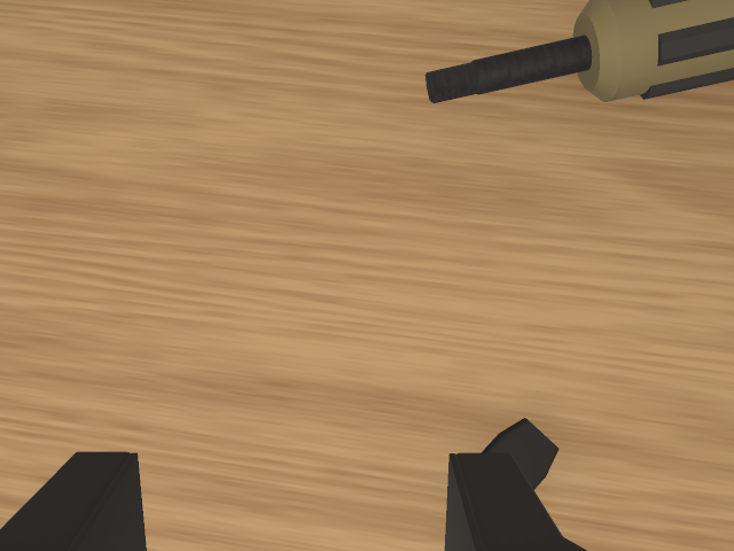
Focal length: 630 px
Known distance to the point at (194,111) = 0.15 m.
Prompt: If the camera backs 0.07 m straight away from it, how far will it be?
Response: 0.22 m

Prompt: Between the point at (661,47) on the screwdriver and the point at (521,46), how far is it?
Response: 0.034 m

